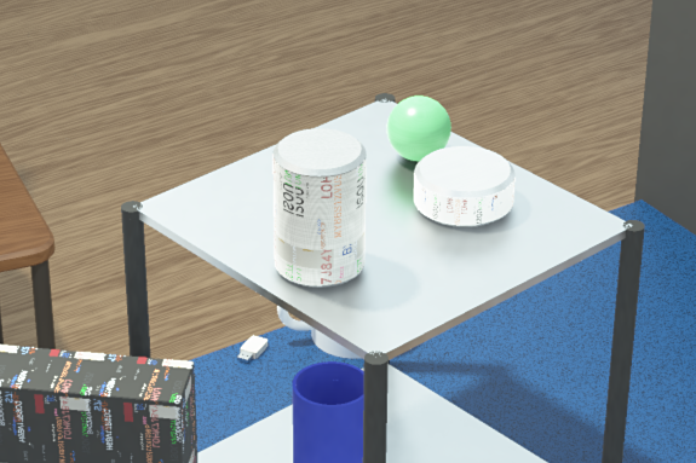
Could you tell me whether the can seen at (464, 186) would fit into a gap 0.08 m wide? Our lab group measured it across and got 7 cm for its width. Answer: Yes
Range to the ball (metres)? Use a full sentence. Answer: The range from the camera to the ball is 1.64 m.
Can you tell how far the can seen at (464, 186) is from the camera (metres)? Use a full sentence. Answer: Measured from the camera, the can seen at (464, 186) is 1.58 m away.
